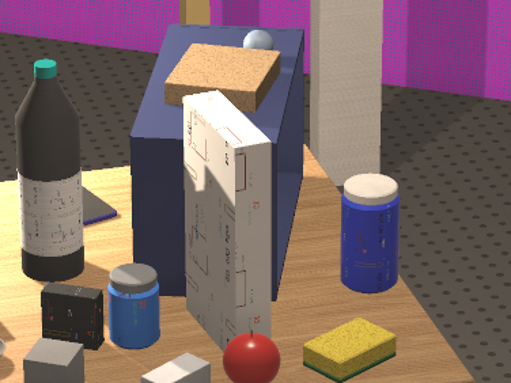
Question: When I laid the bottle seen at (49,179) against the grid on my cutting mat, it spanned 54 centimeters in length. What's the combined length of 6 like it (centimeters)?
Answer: 324cm

